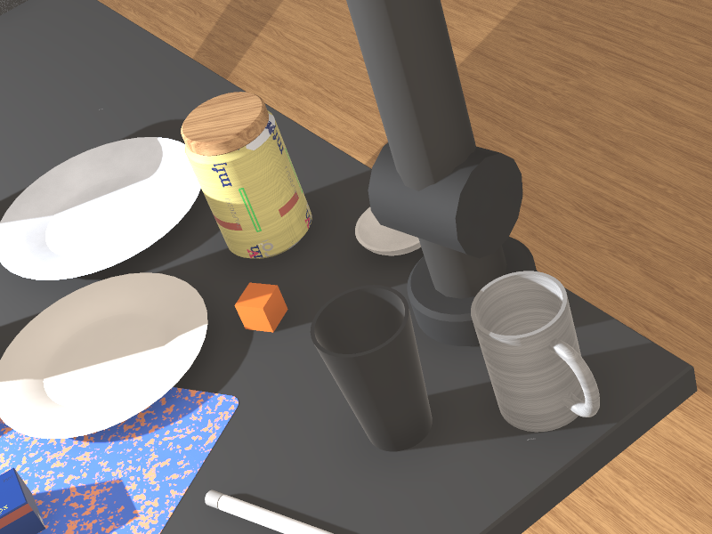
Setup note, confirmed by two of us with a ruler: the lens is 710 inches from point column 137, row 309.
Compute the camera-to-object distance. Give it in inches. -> I think there's been a mix-up: it looks like 44.4 inches, not 710 inches.
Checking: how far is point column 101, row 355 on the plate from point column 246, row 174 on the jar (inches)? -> Roughly 8.1 inches
